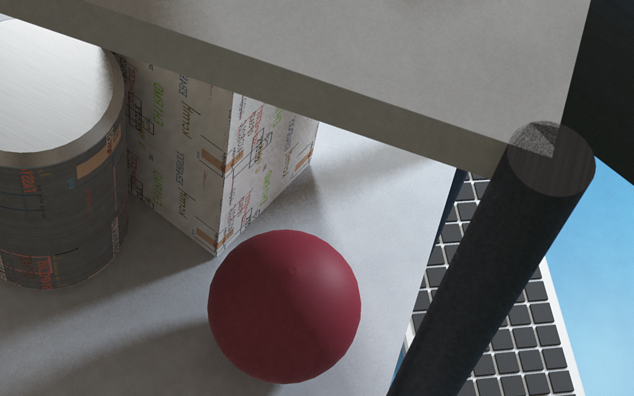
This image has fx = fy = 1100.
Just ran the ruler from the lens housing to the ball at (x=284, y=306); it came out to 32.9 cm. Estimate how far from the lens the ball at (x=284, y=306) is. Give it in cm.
32.9 cm
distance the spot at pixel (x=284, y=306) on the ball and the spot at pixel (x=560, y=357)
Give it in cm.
32.9 cm
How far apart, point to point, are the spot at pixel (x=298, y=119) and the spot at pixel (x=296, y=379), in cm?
8.7 cm
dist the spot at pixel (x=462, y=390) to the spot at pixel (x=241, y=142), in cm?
30.8 cm
